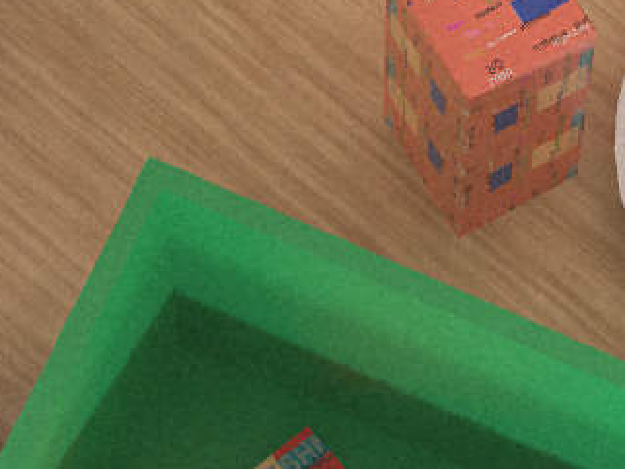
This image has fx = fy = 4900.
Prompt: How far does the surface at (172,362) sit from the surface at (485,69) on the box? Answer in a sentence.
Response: The surface at (485,69) on the box and the surface at (172,362) are 0.8ft apart.

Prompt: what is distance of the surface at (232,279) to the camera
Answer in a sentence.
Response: Relative to the camera, the surface at (232,279) sits at a depth of 7.2ft.

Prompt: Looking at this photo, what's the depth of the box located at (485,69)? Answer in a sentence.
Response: The box located at (485,69) sits 7.1ft from the camera.

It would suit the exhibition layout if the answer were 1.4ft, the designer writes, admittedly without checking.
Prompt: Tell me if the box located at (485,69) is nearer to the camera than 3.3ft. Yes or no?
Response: No.

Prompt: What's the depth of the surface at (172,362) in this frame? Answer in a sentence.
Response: The z-distance from the camera to the surface at (172,362) is 7.6ft.

